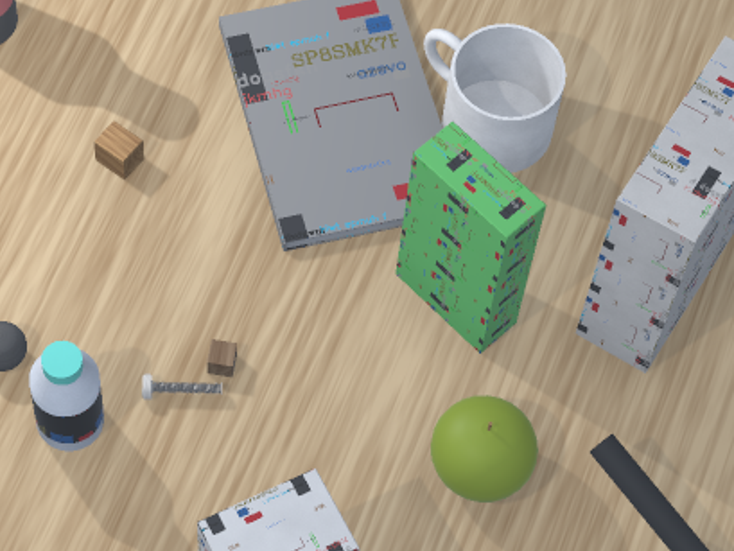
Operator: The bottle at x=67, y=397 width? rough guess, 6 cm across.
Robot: 5 cm wide.
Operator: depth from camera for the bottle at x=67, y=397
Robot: I'd say 169 cm.
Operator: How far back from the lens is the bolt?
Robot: Looks like 177 cm.
